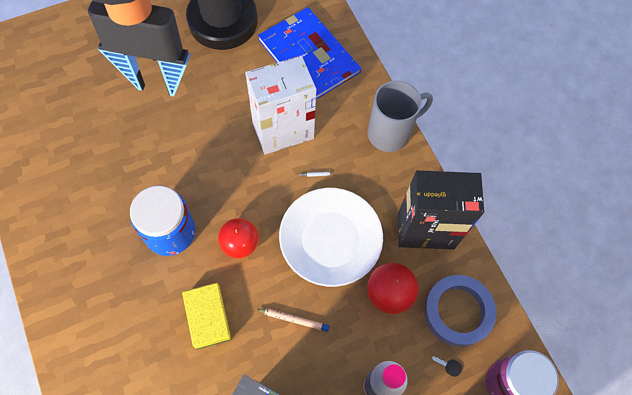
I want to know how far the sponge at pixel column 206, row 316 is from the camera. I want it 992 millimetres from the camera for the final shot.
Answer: 935 millimetres
